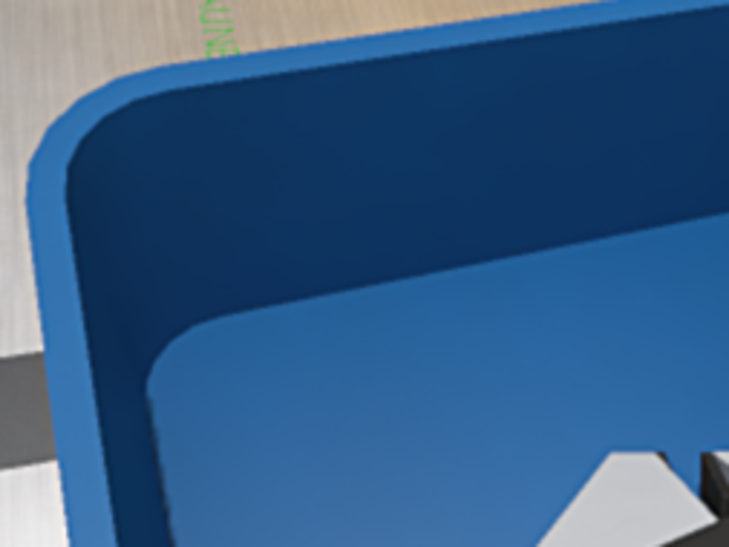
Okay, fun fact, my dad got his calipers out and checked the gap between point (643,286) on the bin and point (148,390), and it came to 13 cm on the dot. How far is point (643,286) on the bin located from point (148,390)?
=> 13 cm
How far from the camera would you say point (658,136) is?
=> roughly 26.4 cm
